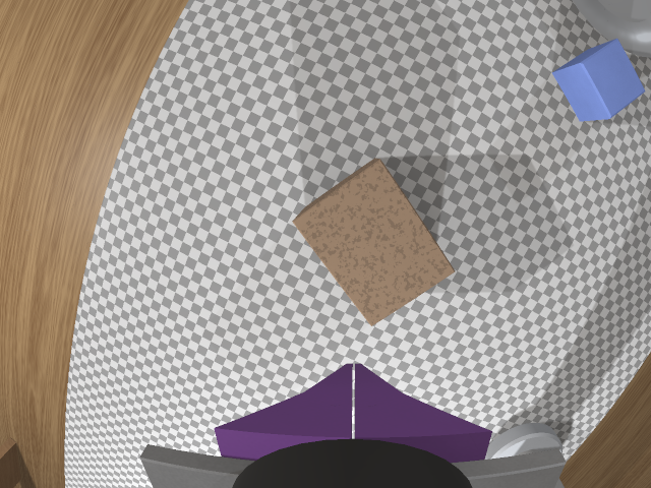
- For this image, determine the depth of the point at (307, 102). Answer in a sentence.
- Its depth is about 27.4 centimetres.
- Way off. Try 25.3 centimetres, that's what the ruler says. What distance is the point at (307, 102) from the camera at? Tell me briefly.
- 25.3 centimetres.
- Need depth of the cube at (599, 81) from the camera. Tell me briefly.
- 19.2 centimetres.
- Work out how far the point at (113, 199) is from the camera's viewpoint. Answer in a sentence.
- It's 28 centimetres away.
